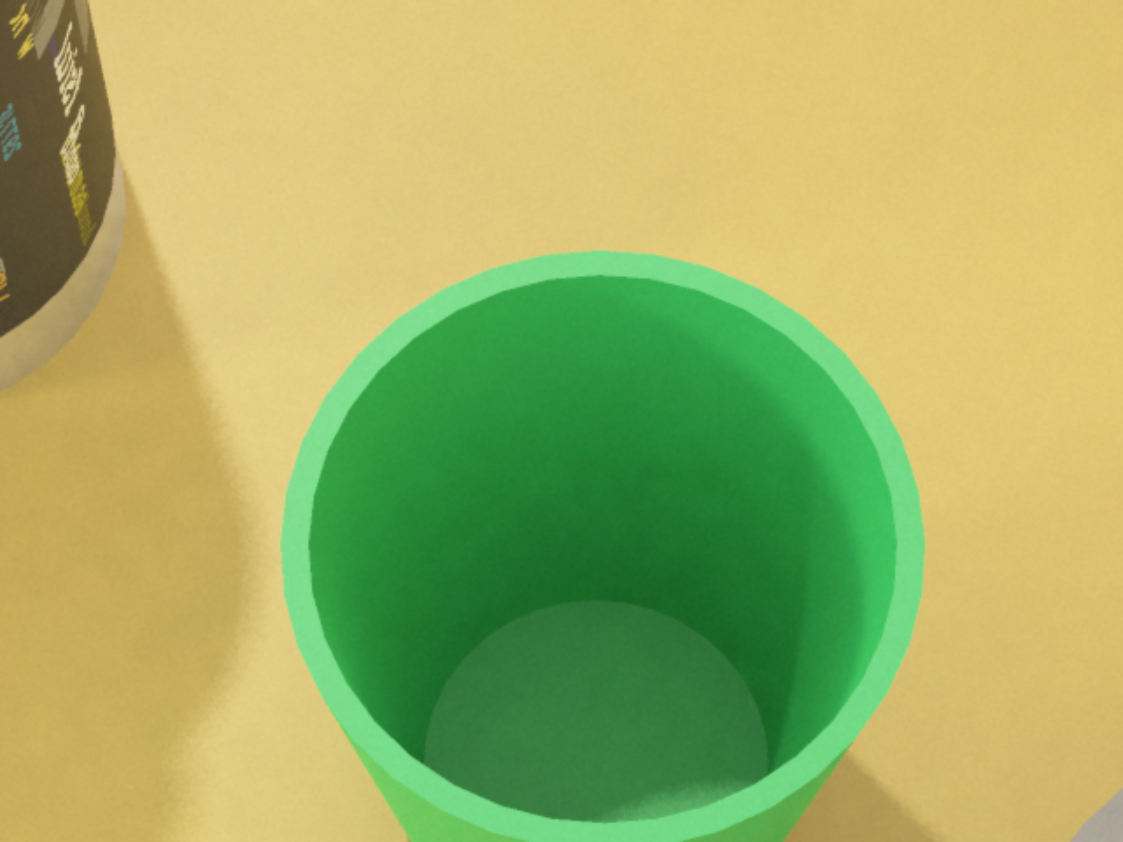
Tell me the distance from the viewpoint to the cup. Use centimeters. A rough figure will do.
54 cm, roughly.
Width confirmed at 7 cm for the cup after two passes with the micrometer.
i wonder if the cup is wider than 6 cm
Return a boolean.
True
